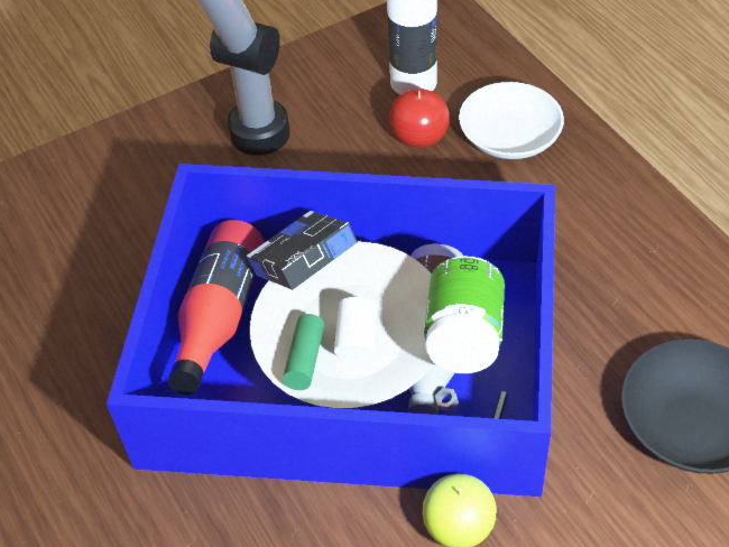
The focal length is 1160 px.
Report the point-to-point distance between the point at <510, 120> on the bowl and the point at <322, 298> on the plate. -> 39 cm.
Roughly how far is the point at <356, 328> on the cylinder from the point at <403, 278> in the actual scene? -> 10 cm.
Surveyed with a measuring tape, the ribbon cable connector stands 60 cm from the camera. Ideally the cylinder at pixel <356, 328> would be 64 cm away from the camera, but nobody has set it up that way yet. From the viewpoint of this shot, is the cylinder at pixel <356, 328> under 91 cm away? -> Nope.
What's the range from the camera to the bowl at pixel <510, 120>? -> 143 cm.
